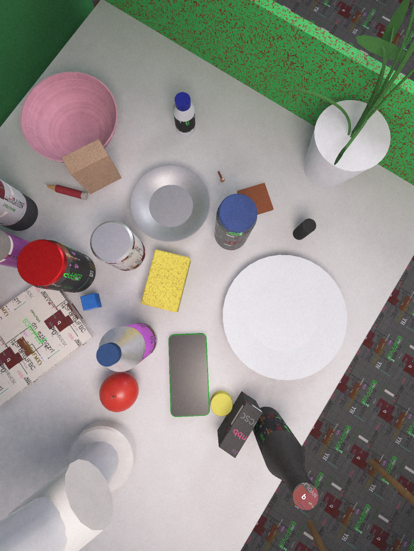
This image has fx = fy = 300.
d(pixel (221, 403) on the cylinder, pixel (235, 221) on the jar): 33.8 centimeters.
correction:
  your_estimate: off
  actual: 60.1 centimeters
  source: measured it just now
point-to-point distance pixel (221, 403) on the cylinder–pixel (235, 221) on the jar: 60.1 centimeters.
